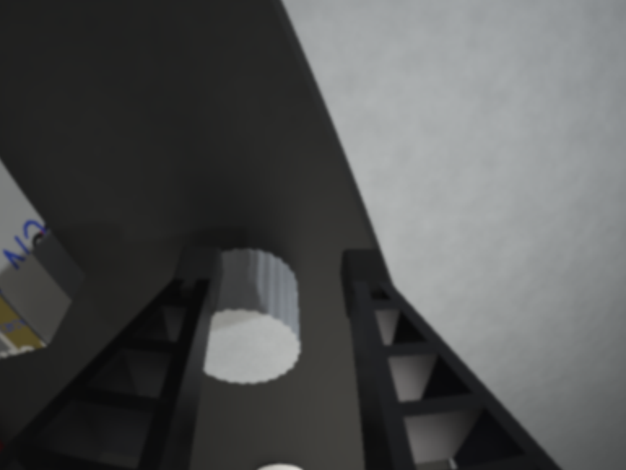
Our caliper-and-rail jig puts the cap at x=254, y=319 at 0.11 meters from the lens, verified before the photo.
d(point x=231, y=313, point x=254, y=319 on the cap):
0.006 meters.
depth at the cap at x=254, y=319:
0.11 meters.
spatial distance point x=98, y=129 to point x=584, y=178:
1.237 meters.
